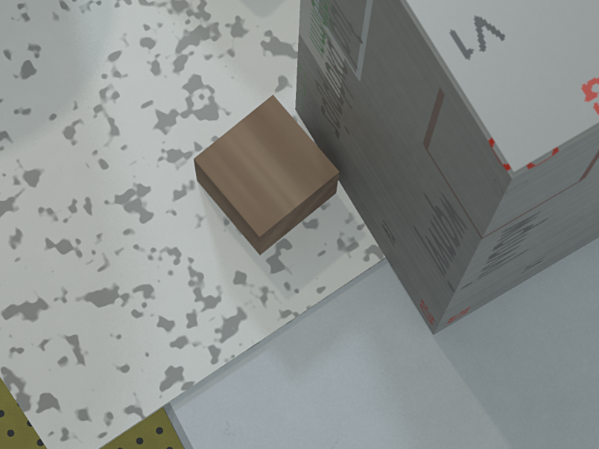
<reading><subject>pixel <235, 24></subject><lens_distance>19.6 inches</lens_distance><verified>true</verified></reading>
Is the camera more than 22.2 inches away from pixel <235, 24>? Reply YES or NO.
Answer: NO.
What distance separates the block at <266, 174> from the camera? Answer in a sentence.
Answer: The range from the camera to the block at <266, 174> is 18.5 inches.
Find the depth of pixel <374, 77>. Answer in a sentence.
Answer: Seen from the camera, pixel <374, 77> lies at a depth of 15.2 inches.
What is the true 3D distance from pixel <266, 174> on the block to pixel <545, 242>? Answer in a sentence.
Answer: Between pixel <266, 174> on the block and pixel <545, 242>, the distance is 2.6 inches.
